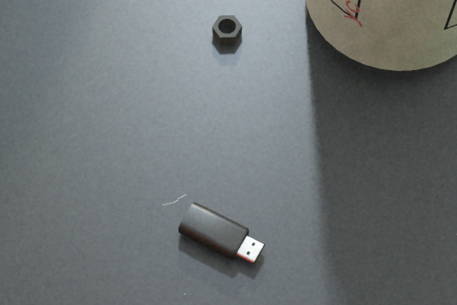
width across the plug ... 1.2 cm
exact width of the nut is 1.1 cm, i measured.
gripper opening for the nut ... 1.1 cm
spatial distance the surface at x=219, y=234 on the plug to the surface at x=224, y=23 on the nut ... 9.2 cm
